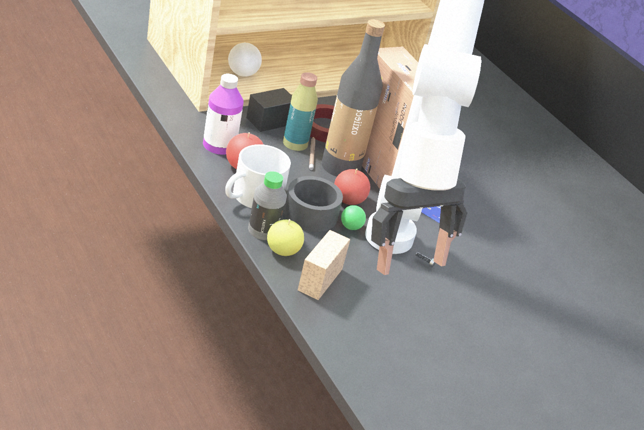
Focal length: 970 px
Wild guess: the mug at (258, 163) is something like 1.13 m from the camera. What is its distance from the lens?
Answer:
1.72 m
